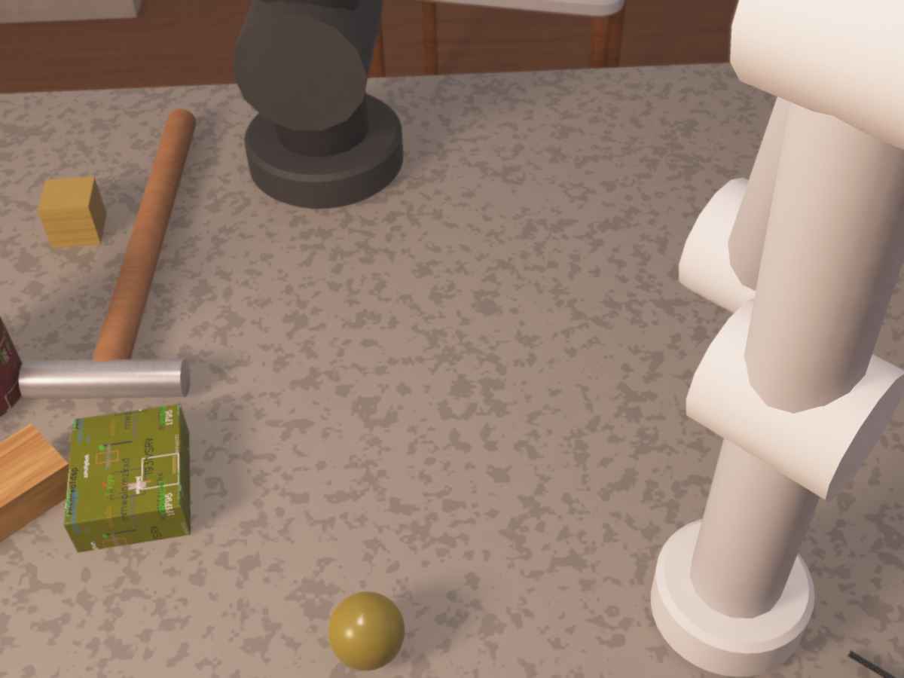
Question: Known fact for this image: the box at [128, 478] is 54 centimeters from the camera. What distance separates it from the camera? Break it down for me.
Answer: Distance from the camera = 54.0 cm (given)
Answer: 54.0 cm
